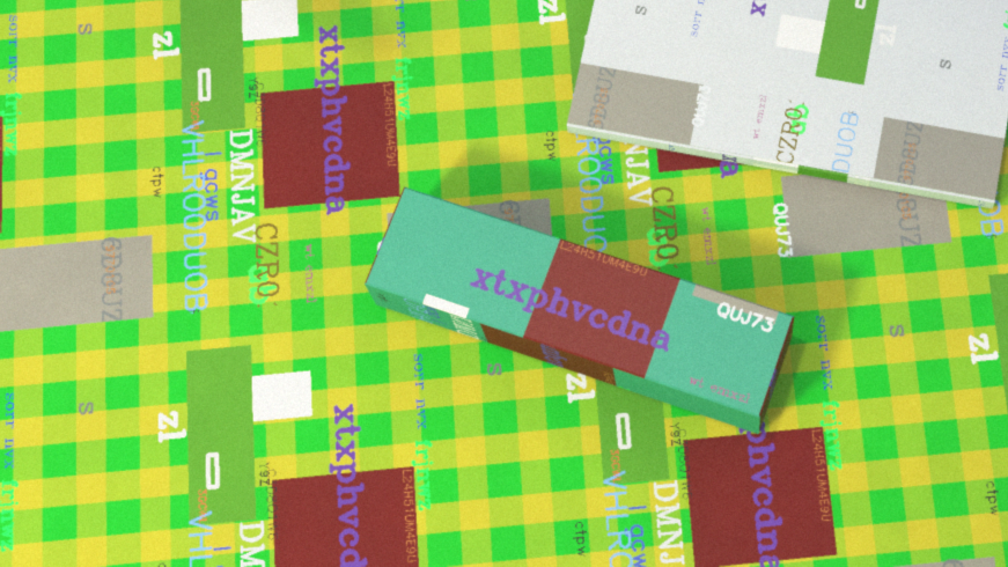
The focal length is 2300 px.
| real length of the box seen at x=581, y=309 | 18 cm. |
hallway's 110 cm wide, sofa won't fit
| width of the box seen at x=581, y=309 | 5 cm. |
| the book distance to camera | 107 cm. |
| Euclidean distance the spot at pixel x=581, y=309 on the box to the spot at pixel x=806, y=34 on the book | 17 cm. |
